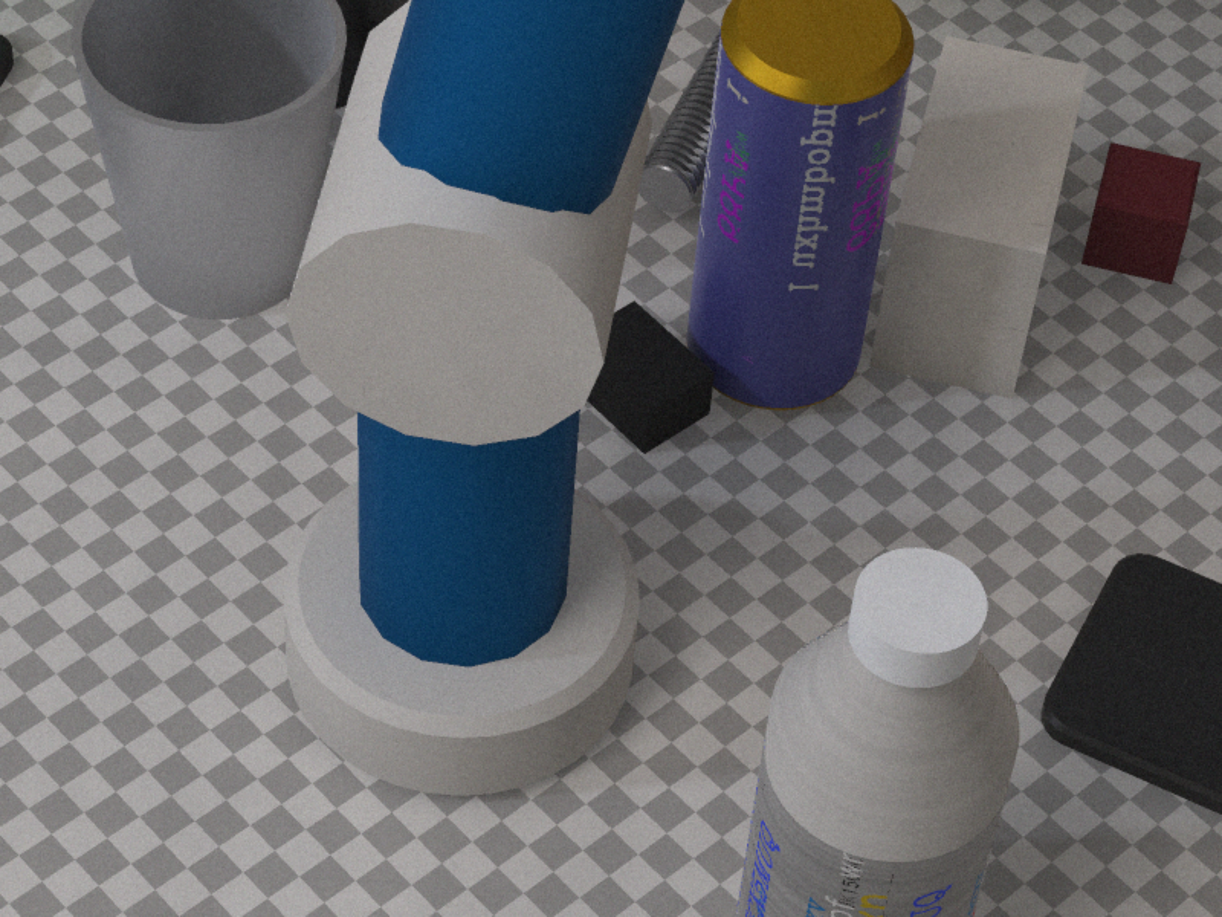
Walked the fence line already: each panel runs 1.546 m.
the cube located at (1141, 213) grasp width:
0.029 m.
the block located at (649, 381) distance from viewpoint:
0.928 m.
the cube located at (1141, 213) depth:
0.971 m.
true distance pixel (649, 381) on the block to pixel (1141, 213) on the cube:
0.166 m.
